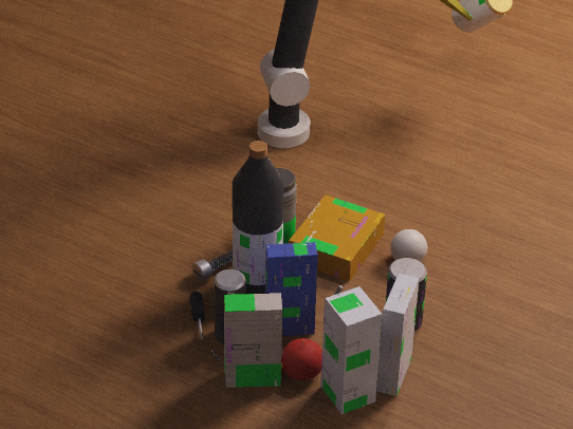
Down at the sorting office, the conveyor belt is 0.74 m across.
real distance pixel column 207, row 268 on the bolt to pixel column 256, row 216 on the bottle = 0.19 m
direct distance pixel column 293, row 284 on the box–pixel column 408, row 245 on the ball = 0.28 m
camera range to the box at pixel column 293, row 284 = 2.69 m
